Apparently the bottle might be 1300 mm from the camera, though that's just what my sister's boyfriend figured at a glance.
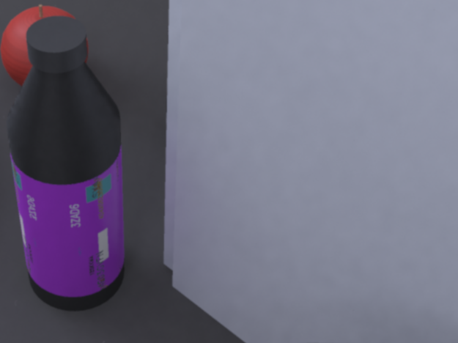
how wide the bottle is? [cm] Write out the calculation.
Distance from the camera ≈ 48.9 cm
Edges: (12, 167), (121, 159)
Apparent size = sqrt((121 - 12)^2 + (167 - 159)^2) = 109 px
Focal length ≈ 900 px
True size = distance from the camera * apparent size / focal length = 48.9 * 109 / 900 = 5.9 cm
